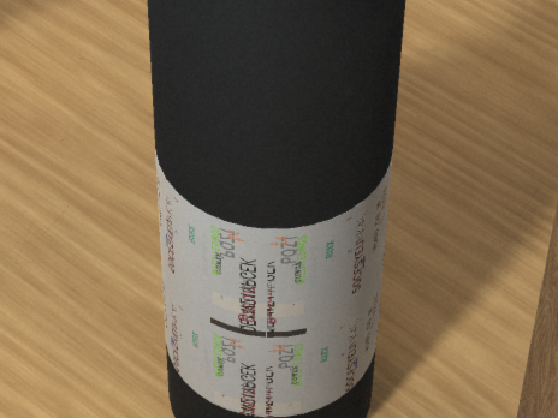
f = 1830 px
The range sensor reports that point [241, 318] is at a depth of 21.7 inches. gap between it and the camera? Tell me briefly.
The depth is 21.7 inches.
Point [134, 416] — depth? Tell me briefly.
It's 24.6 inches away.
